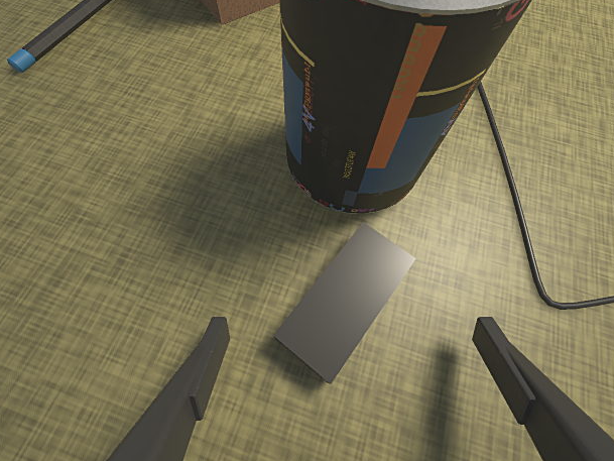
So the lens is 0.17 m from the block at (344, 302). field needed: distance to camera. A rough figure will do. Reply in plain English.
The camera is 0.17 m from the block at (344, 302).
